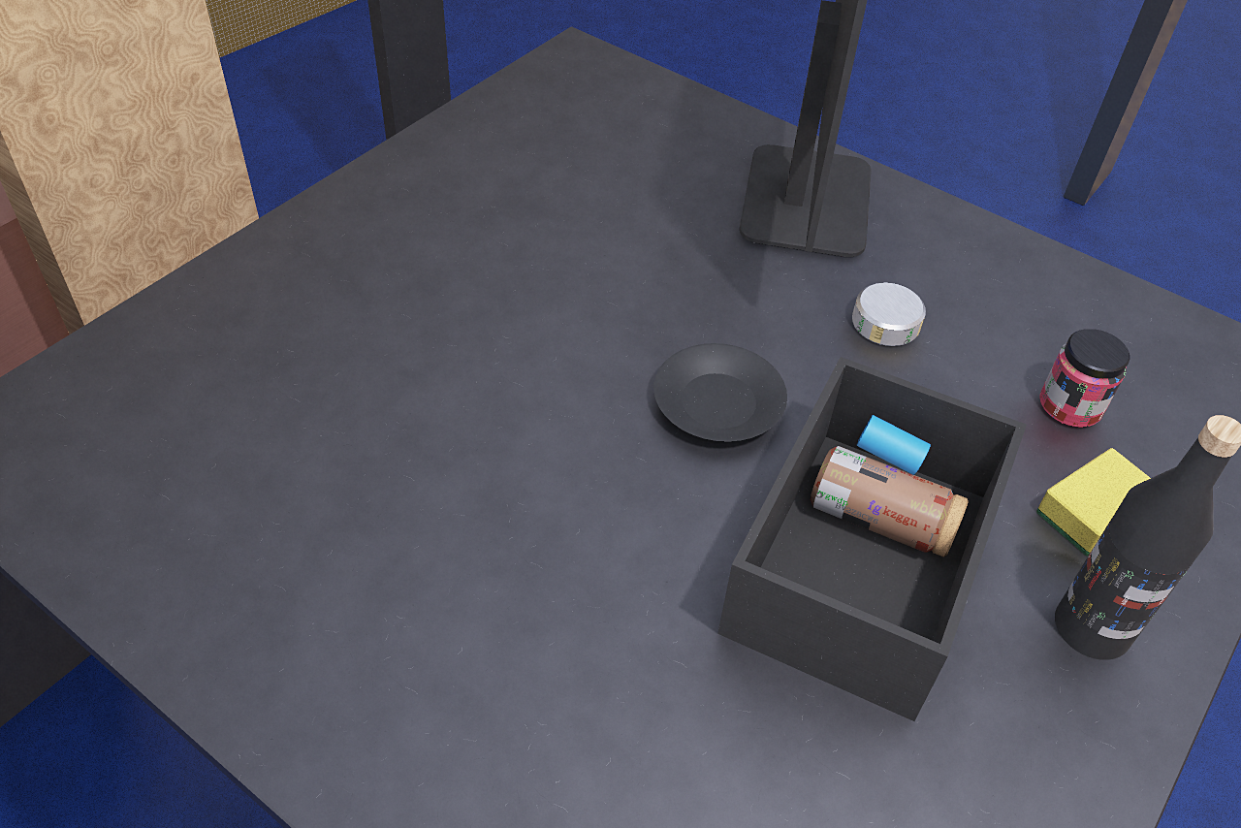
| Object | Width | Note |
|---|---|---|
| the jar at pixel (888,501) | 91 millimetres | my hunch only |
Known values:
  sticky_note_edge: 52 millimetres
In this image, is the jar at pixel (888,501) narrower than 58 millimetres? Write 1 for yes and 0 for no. 0
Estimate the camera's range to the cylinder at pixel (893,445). 1151 millimetres
